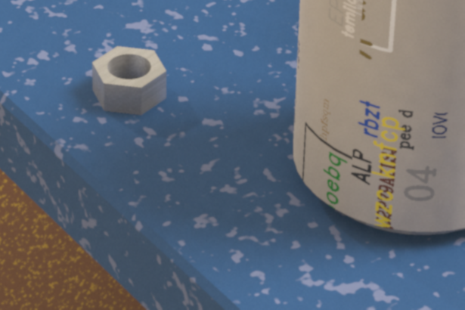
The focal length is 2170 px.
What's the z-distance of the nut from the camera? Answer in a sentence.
I'd estimate 24.9 in.

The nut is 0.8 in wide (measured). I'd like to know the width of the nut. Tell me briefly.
From what you told me, 0.8 in.

